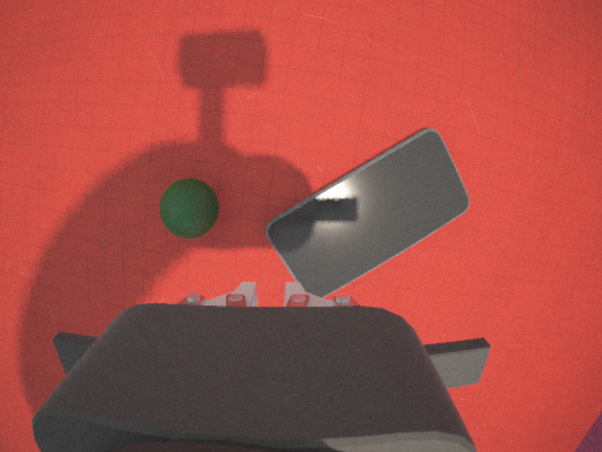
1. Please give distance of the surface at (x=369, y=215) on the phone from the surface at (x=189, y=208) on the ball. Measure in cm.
11.9 cm
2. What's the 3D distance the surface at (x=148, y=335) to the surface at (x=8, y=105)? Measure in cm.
29.8 cm
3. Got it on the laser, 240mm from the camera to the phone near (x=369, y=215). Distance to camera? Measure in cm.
24 cm
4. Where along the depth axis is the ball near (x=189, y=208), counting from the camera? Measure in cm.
20.3 cm
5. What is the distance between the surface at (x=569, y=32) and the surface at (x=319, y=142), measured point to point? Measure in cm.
27.9 cm
